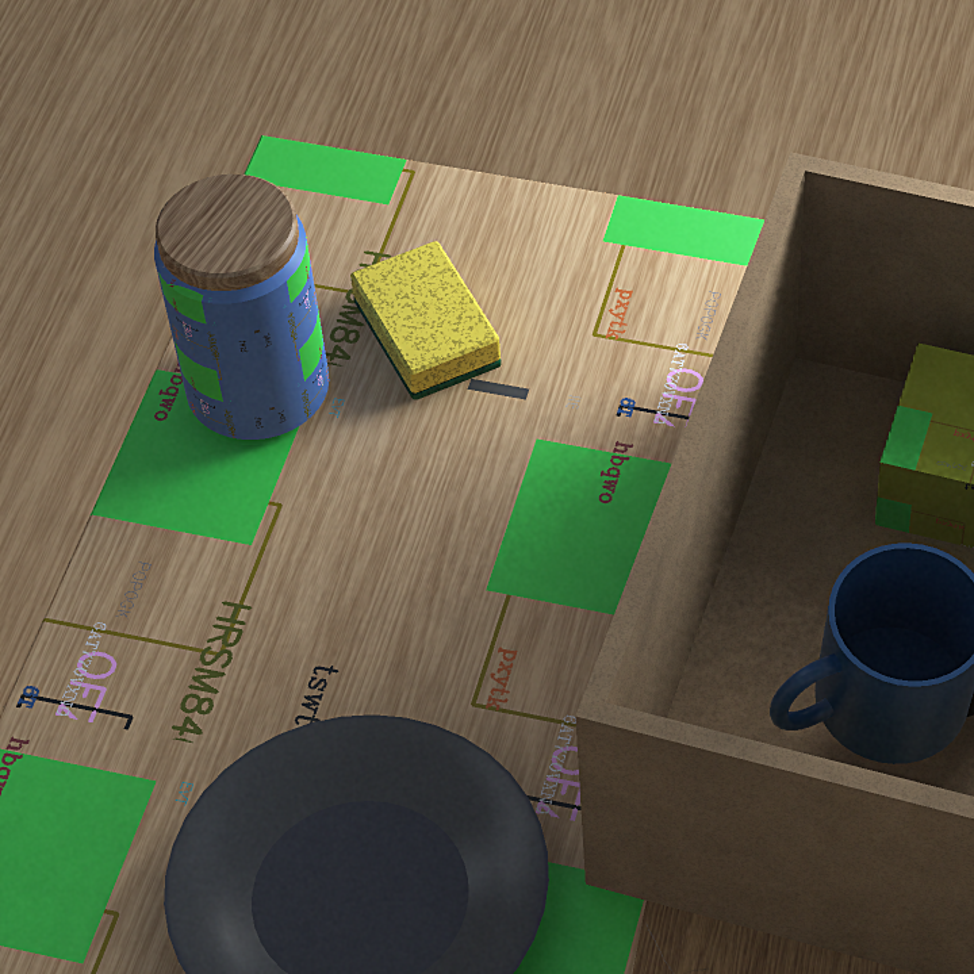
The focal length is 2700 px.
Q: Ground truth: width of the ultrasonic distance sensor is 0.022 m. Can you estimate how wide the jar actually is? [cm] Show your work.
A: Depth ≈ 158.1 cm
Edge pixels: (169, 323), (314, 289)
Span in the image = √((314 - 169)² + (323 - 289)²) = 149 px
Real span = depth · span in the image / focal length = 158.1 · 149 / 2700 = 8.7 cm
